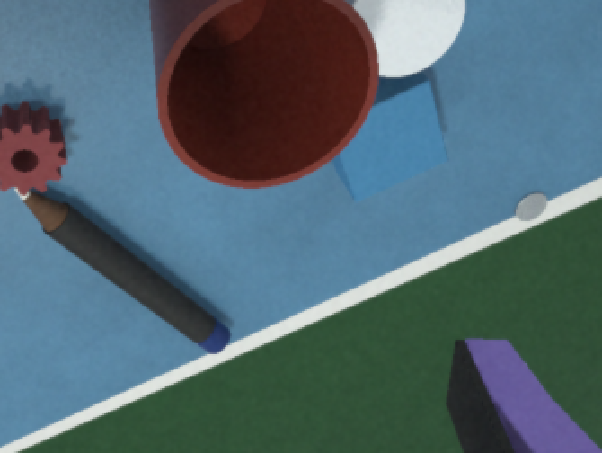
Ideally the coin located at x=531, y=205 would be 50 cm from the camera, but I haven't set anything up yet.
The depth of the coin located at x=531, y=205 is 42.5 cm.
